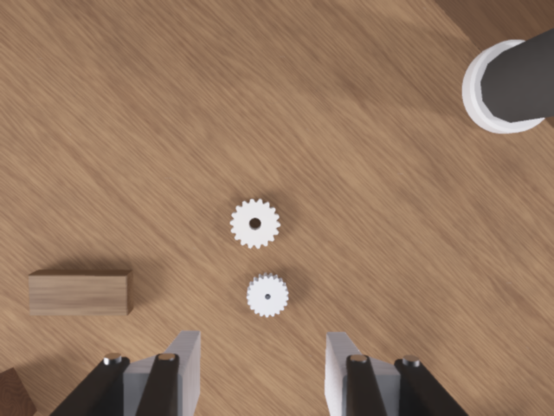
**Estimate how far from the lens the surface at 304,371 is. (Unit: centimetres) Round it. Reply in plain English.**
The range from the camera to the surface at 304,371 is 48 centimeters.

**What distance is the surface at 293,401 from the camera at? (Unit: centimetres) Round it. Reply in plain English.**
The range from the camera to the surface at 293,401 is 48 centimeters.

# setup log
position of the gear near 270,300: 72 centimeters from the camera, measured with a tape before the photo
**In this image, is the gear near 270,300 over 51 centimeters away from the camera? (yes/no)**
Yes

